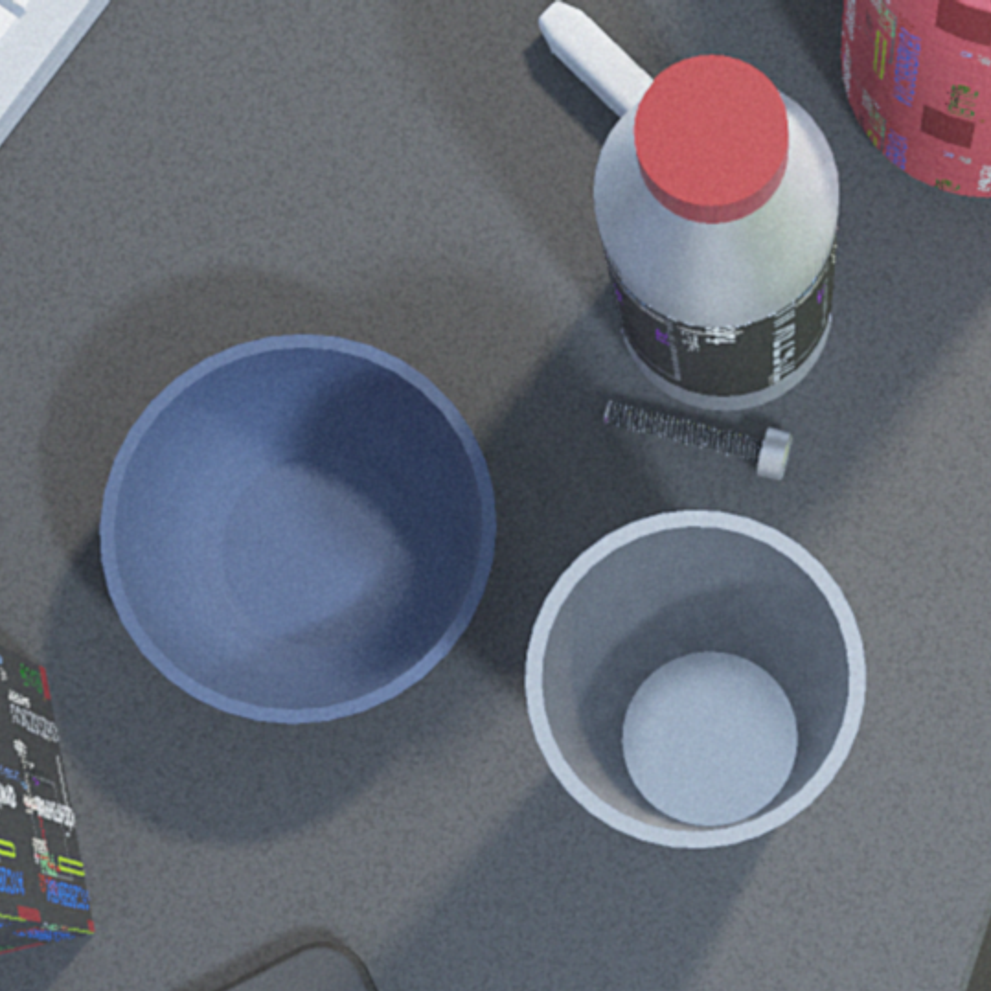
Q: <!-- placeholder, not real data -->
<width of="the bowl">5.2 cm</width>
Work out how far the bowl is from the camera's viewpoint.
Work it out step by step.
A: Real size ≈ 8.7 cm
Endpoints: (158, 667), (436, 389)
Size in the image = √((436 − 158)² + (667 − 389)²) = 393 px
Focal length ≈ 2990 px
Distance = focal length × real size ÷ size in the image = 2990 × 8.7 ÷ 393 = 66.2 cm
